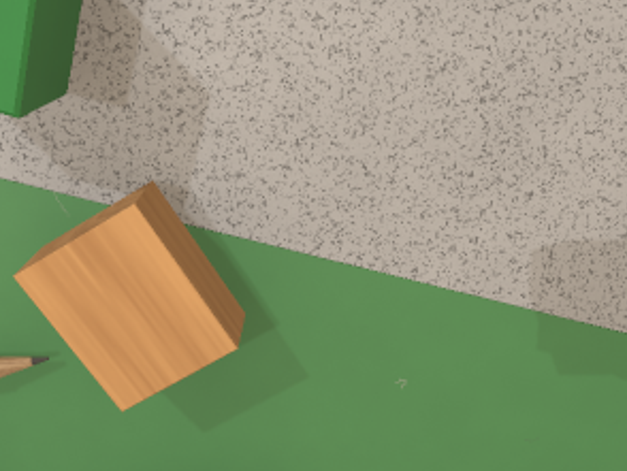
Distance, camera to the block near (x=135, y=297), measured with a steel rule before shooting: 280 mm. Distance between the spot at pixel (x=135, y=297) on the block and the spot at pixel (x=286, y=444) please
100 mm
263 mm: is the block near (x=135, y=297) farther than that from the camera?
yes
